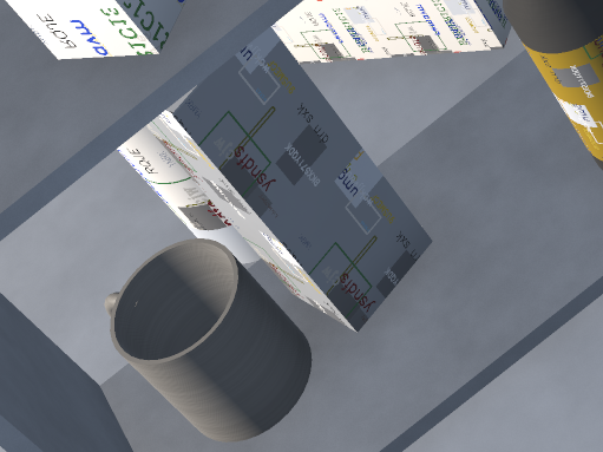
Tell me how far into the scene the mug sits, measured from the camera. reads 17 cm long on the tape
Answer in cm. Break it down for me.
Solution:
Physical size ≈ 17.0 cm (as stated)
Opposite edges: (140, 266), (283, 416)
Apparent size = sqrt((283 - 140)^2 + (416 - 266)^2) = 207 px
Focal length ≈ 1750 px
Depth = focal length * physical size / apparent size = 1750 * 17.0 / 207 = 143.7 cm
